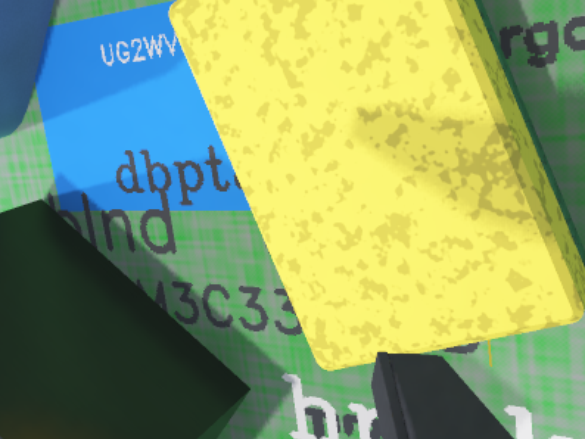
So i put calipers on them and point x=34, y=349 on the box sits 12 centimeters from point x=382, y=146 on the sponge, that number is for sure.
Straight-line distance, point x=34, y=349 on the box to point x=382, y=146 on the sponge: 12 centimeters.
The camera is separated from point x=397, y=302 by 18 centimeters.
